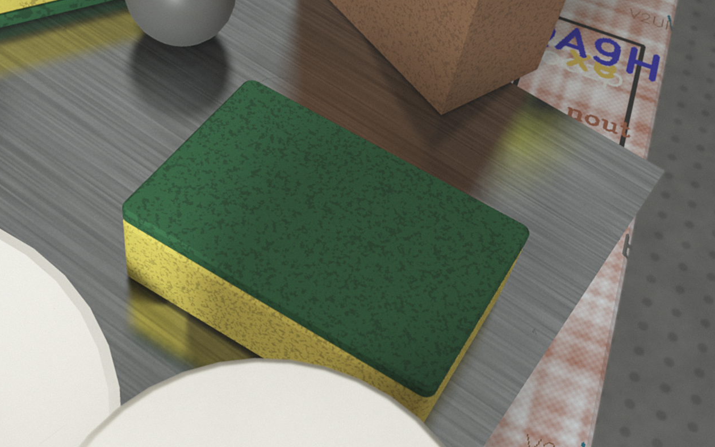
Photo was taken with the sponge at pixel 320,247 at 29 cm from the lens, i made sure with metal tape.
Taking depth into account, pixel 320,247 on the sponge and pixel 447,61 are 11.1 cm apart.
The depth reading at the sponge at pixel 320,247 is 29 cm.
